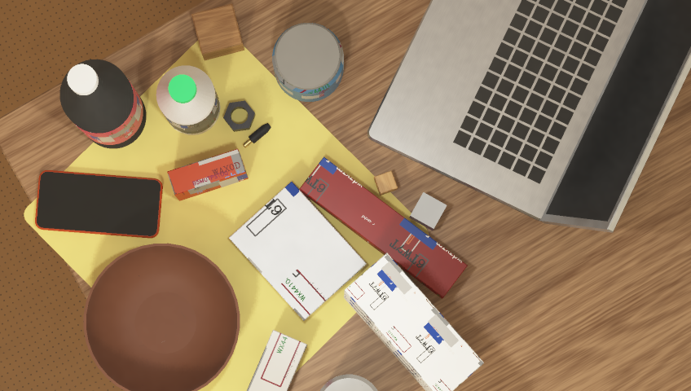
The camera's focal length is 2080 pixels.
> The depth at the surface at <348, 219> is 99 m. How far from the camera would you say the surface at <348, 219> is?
I think there's been a mix-up: it looks like 2.36 m, not 99 m.
